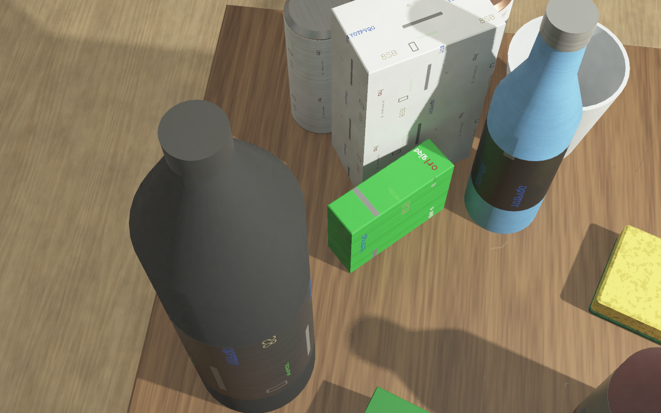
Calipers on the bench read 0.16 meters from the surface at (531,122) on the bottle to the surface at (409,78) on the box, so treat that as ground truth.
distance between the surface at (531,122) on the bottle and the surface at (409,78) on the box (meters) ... 0.16
